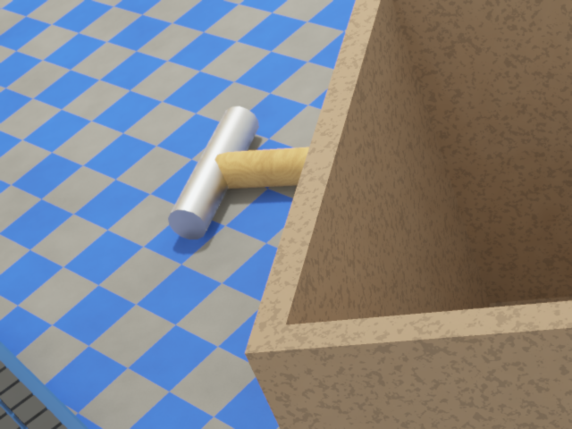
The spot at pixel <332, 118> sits 635 millimeters from the camera.
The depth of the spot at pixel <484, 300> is 827 millimeters.
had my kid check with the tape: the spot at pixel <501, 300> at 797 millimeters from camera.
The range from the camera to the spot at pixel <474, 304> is 768 millimeters.
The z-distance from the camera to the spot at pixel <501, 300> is 797 millimeters.
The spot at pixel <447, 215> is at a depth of 736 millimeters.
